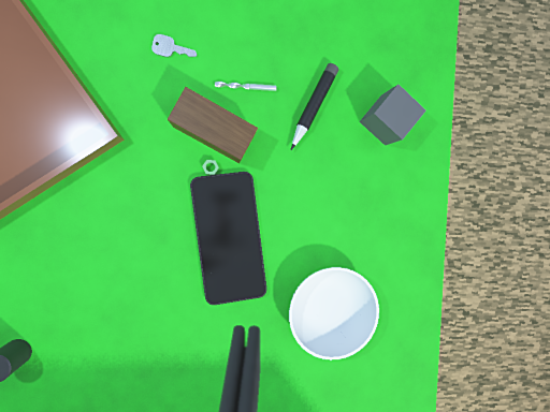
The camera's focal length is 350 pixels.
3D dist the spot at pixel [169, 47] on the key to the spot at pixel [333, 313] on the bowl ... 36.5 centimeters
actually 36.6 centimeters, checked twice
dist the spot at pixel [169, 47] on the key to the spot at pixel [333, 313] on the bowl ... 36.6 centimeters
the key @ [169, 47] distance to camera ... 39.6 centimeters
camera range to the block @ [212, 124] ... 36.5 centimeters
